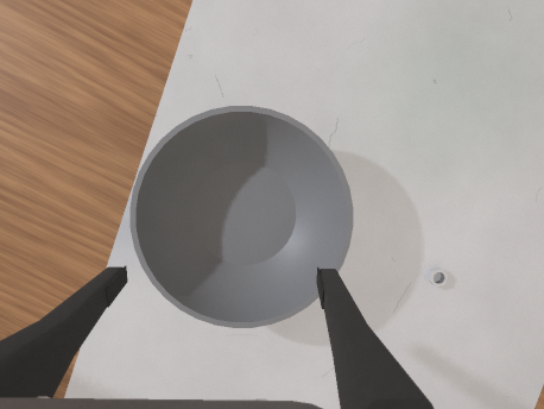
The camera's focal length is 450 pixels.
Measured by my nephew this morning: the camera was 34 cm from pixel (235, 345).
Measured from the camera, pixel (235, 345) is 34 cm away.
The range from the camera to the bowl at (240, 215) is 33 cm.
